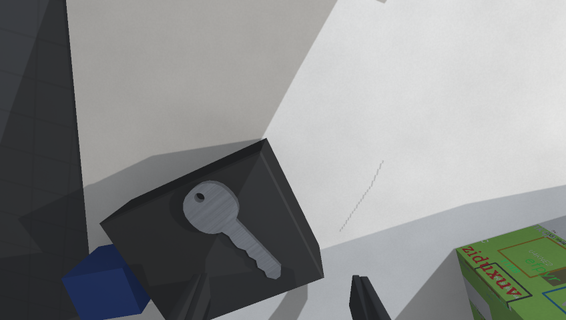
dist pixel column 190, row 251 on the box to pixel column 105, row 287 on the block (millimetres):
44
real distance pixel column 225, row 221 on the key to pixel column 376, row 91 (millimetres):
84
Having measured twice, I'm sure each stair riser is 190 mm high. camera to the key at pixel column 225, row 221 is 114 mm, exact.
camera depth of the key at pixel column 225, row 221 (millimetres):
114
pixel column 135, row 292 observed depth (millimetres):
131
